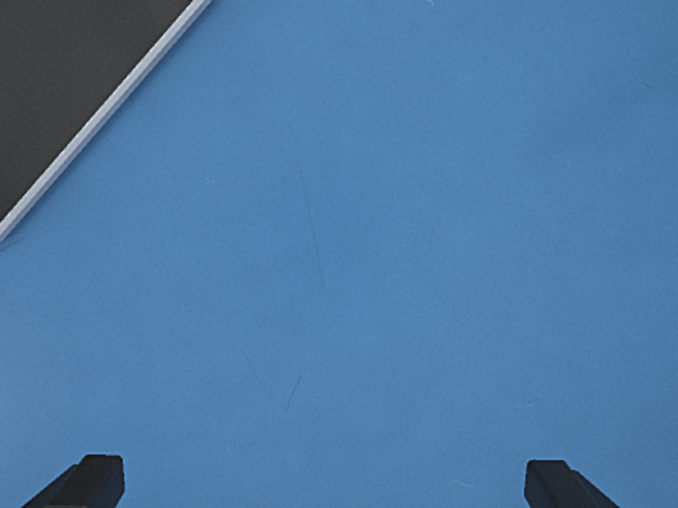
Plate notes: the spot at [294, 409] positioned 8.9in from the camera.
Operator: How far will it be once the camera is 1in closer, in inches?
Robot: 7.9in
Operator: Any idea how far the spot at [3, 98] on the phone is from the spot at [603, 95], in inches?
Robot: about 9.4in
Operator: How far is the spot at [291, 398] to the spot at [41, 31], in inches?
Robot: about 7.1in
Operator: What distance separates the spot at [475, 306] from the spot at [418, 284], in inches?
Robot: about 1.1in
